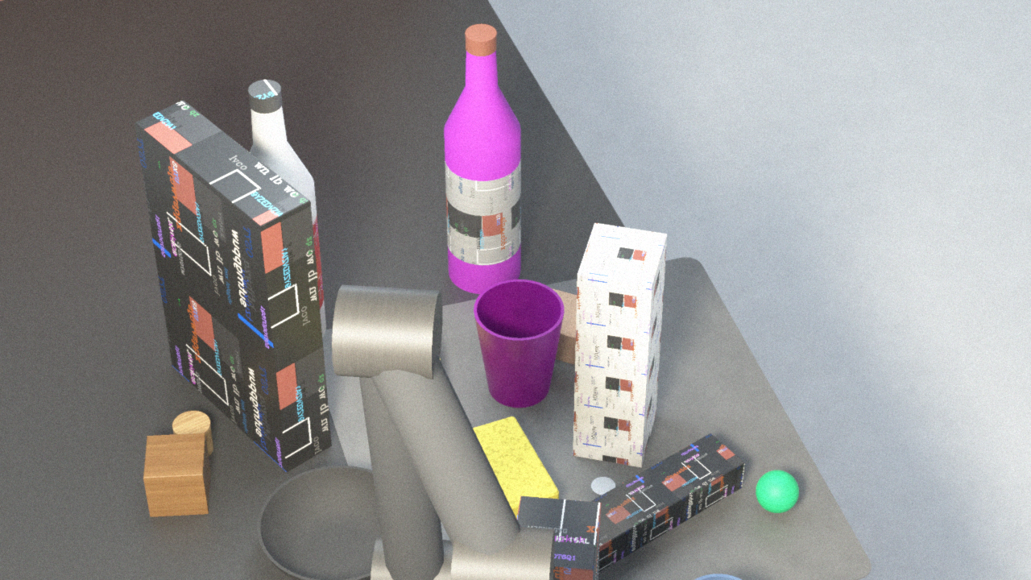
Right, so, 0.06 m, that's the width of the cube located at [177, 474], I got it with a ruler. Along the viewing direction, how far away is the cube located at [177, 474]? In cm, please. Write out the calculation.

True size ~ 6.0 cm (your figure)
Endpoints: (143, 476), (210, 473)
Size in pixels = sqrt((210 - 143)**2 + (476 - 473)**2) = 67 px
Focal length ~ 2070 px
Depth = focal length * true size / size in pixels = 2070 * 6.0 / 67 = 185.4 cm
